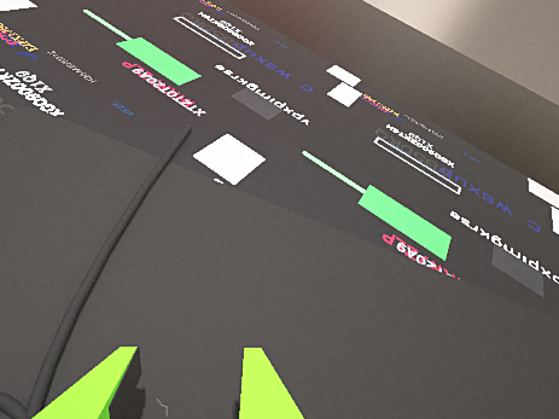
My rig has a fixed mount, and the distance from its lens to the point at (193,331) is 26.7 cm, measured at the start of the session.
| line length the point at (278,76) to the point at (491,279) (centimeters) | 38.4 |
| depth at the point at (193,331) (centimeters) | 26.7 |
